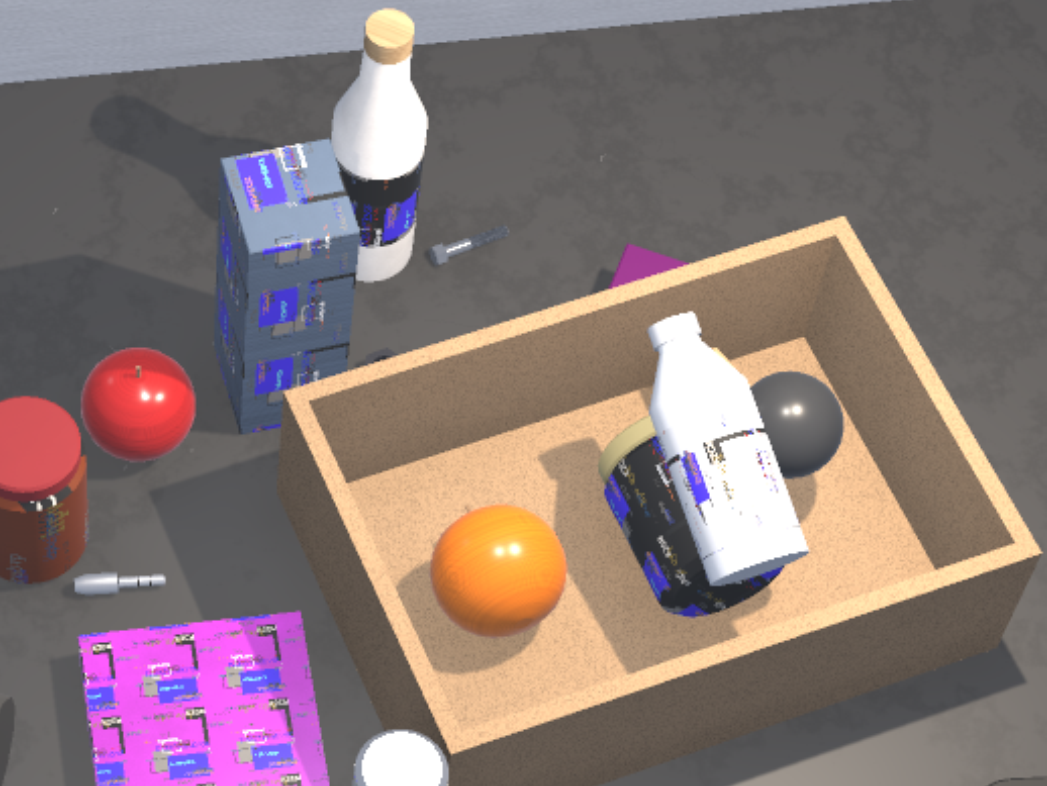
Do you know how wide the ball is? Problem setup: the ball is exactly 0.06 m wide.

0.06 m.

